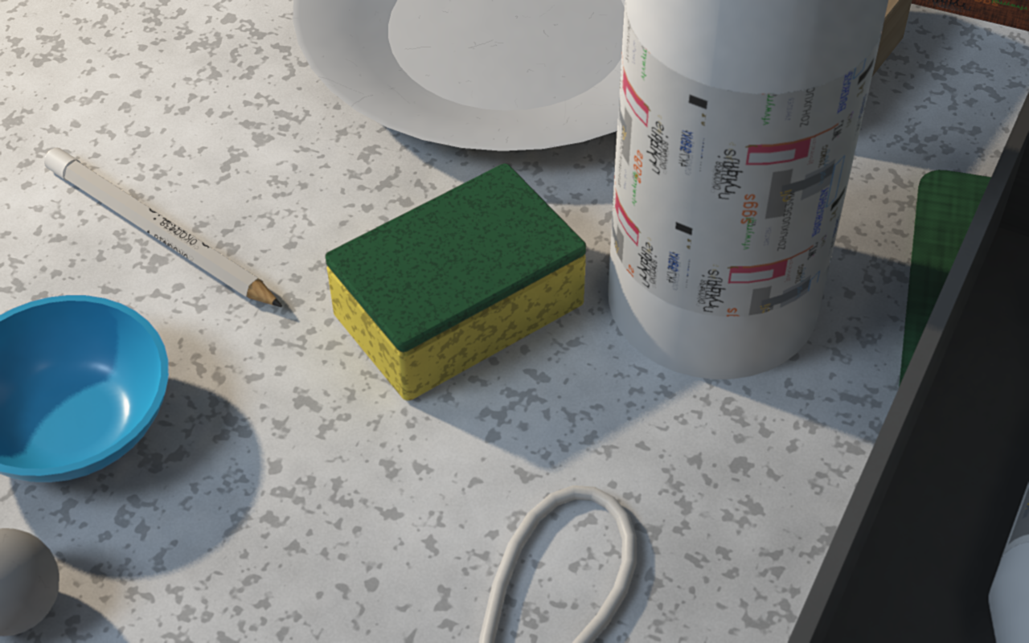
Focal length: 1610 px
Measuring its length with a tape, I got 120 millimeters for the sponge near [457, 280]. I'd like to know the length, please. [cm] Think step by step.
Actual size = 12.0 cm (your figure)
Answer: 12.0 cm
